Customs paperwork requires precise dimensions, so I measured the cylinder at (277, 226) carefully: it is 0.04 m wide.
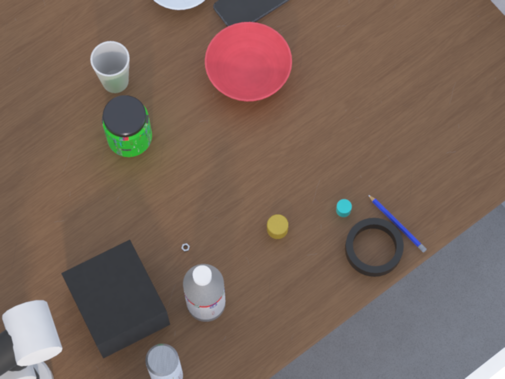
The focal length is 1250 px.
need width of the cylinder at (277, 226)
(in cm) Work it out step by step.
Actual span = 4.0 cm, as given
No estimate is needed, so the answer is 4.0 cm.
